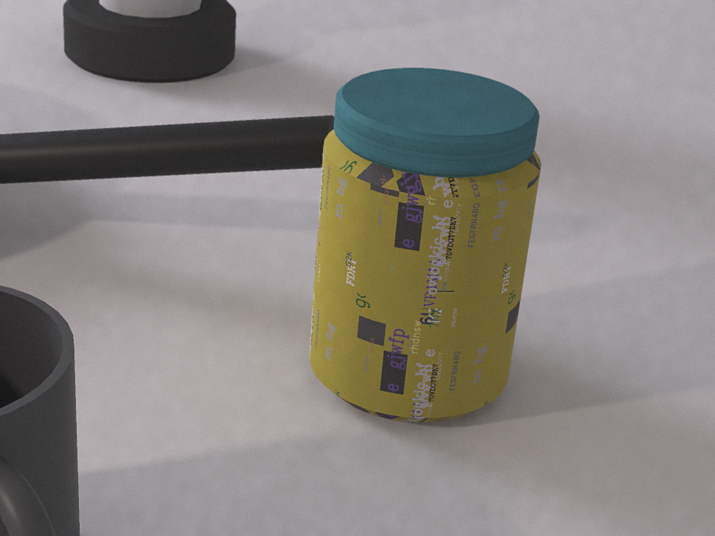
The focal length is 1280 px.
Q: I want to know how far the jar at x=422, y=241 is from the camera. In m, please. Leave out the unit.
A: 0.43
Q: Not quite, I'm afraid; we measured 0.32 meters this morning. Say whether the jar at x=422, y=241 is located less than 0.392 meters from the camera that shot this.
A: Yep.
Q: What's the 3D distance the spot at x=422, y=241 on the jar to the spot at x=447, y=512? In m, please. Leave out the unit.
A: 0.068
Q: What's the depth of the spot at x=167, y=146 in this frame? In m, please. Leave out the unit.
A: 0.4
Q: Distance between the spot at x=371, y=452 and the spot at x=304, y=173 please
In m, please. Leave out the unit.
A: 0.183
